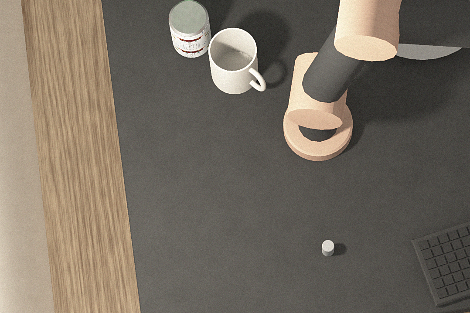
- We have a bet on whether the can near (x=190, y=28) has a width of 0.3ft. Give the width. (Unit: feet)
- ~0.2ft
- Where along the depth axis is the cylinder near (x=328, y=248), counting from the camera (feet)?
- ~9.6ft
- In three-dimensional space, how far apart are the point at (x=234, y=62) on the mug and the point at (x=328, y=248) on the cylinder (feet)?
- ~1.4ft
